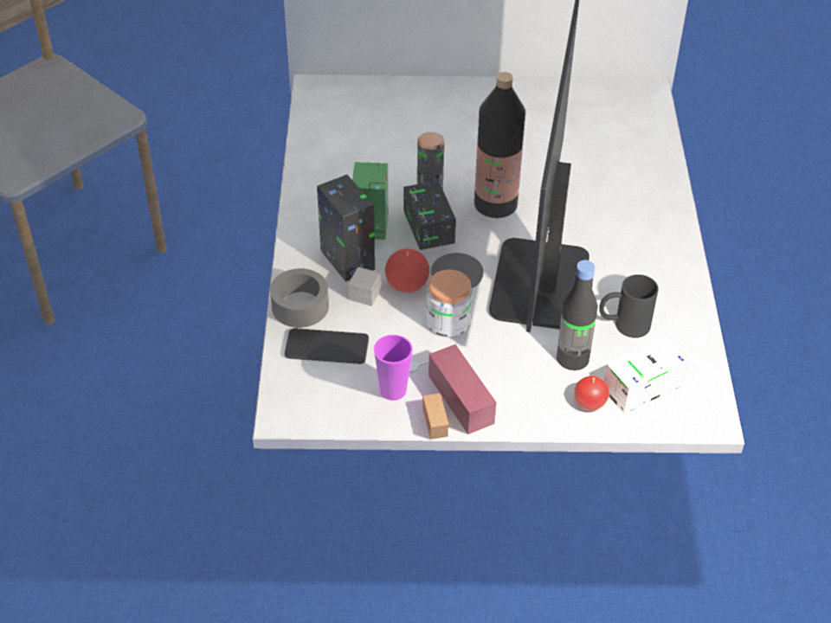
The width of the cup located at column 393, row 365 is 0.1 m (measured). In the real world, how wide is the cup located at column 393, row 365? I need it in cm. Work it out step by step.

Physical size = 10.0 cm, as given
There's nothing to calculate: the width is 10.0 cm.
